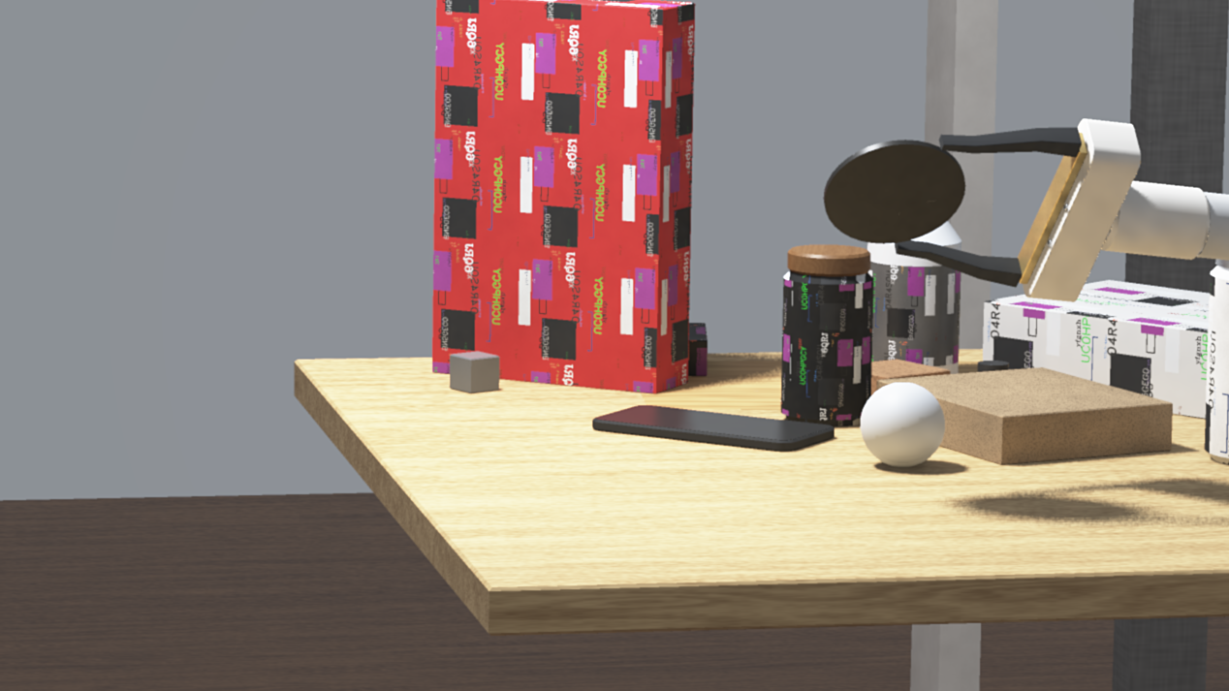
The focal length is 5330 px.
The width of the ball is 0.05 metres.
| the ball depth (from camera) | 3.19 metres |
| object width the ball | 0.05 metres |
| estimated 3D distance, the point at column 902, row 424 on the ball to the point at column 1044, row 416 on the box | 0.1 metres |
